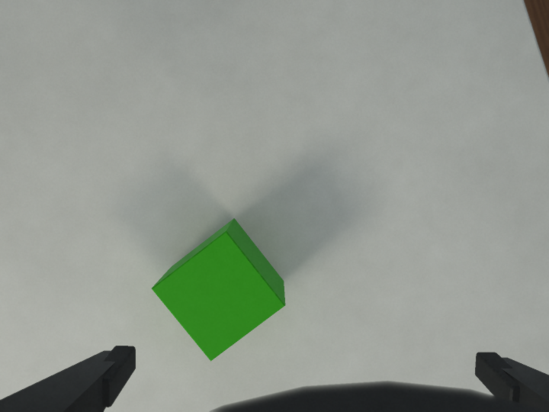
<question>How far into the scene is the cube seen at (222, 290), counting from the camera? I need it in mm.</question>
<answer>224</answer>
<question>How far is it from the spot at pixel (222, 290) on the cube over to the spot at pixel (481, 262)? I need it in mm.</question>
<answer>146</answer>
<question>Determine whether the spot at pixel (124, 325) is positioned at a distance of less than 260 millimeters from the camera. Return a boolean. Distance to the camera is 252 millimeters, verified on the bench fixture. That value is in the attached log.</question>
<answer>true</answer>
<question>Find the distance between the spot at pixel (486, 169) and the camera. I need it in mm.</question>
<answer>243</answer>
